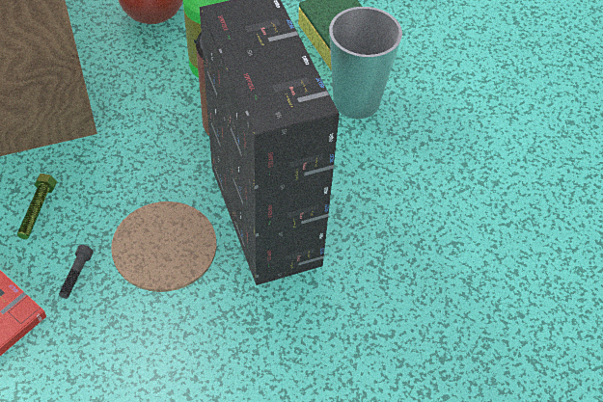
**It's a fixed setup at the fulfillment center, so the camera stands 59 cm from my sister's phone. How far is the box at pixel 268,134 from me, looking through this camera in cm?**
62.2 cm

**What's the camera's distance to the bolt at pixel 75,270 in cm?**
78.3 cm

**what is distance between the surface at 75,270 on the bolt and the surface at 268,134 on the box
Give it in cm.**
27 cm

